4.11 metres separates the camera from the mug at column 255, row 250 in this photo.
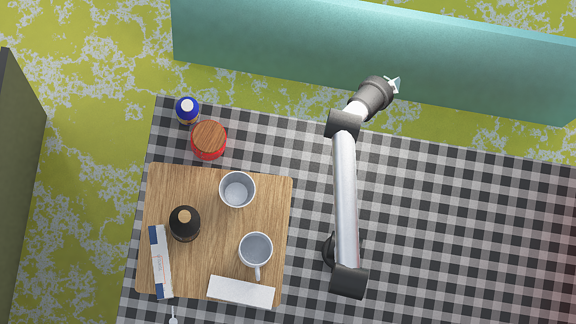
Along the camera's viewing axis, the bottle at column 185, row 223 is 3.85 metres out.
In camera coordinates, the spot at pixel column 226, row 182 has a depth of 4.08 metres.
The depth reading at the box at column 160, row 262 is 4.06 metres.
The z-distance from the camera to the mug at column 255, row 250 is 4.11 metres.
